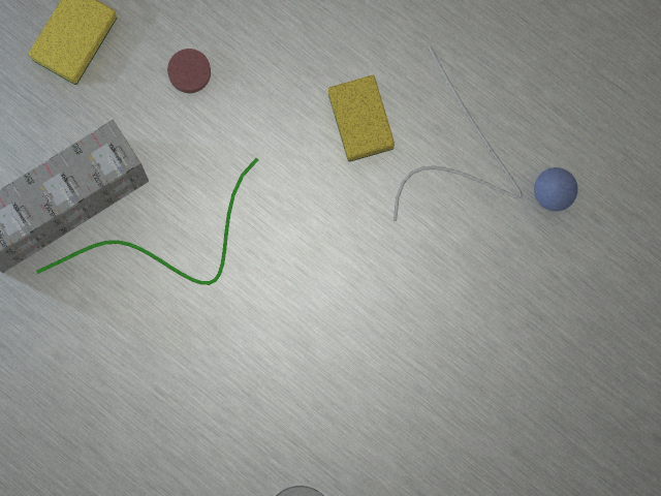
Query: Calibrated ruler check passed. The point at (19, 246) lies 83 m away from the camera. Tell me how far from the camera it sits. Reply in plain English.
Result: Roughly 2.8 m. The 83 m figure must have the wrong number or unit.
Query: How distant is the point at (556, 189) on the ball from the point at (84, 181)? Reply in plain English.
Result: Straight line: 0.6 m.
